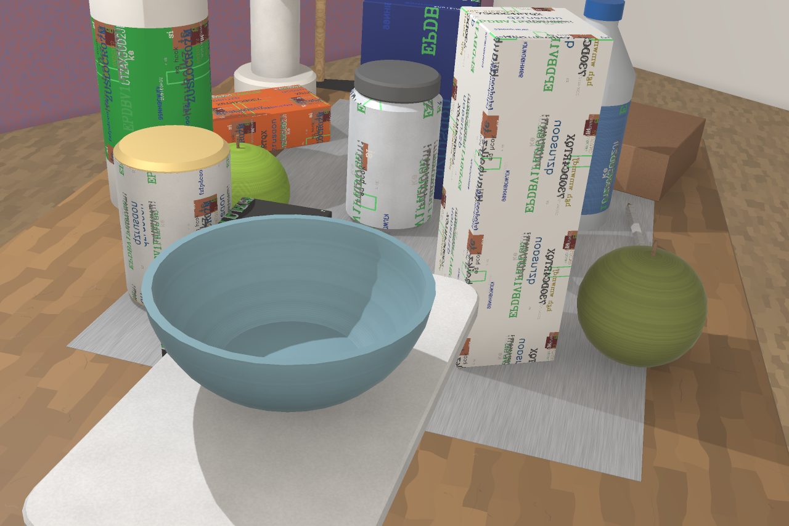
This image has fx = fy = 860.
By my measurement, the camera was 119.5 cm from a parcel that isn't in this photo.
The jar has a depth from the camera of 66.6 cm.
